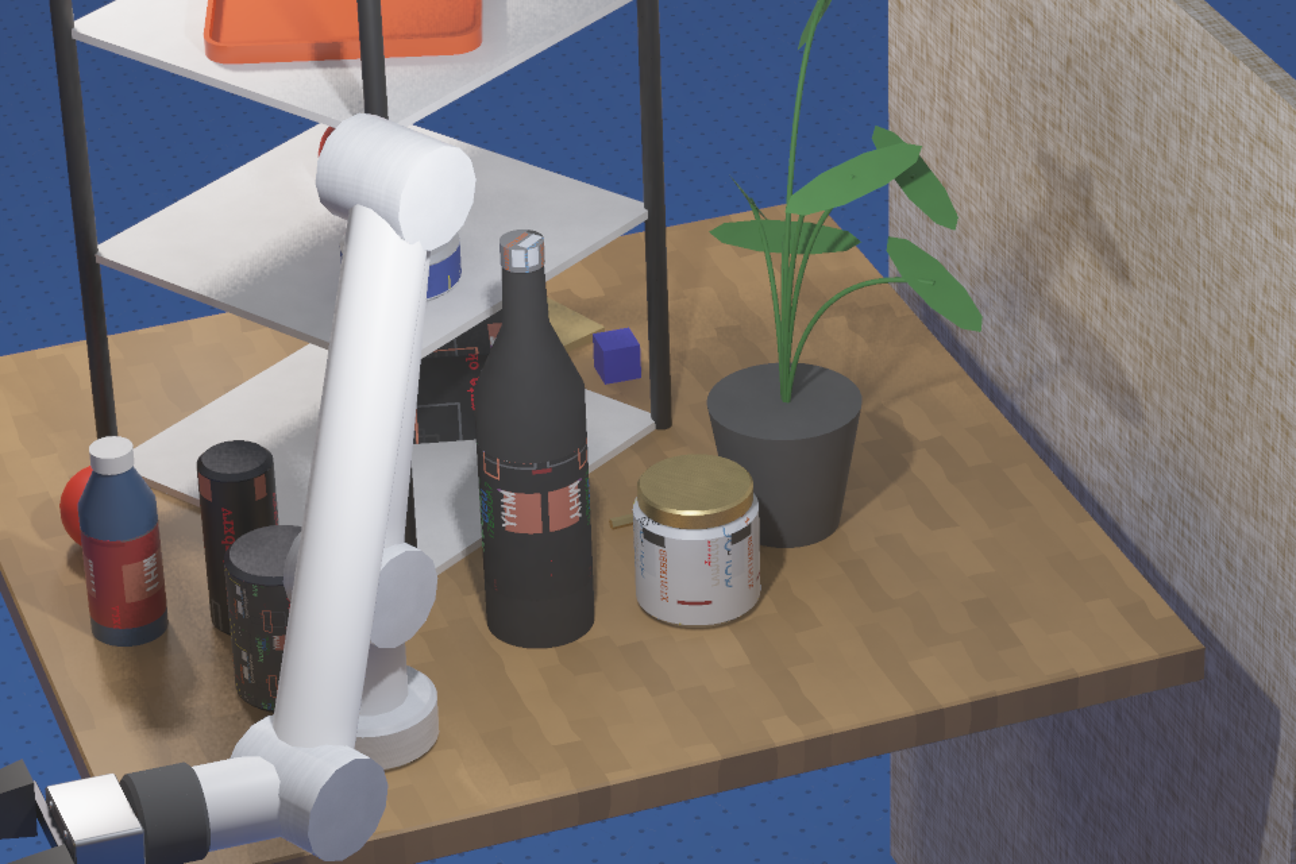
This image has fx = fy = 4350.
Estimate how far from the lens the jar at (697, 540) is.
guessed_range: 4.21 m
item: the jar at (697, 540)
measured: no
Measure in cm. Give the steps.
Physical size ~ 8.6 cm
Opposite edges: (635, 540), (759, 540)
Size in pixels = 759 - 635 = 124 px
Depth = focal length * physical size / size in pixels = 4350 * 8.6 / 124 = 301.7 cm
